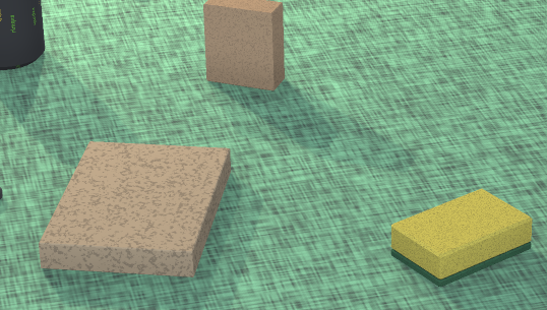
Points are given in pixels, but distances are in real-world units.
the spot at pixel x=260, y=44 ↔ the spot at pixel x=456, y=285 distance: 1.2 ft
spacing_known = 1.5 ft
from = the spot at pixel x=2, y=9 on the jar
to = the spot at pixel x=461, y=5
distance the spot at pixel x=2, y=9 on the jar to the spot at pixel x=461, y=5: 1.5 ft
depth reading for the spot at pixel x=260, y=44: 5.7 ft
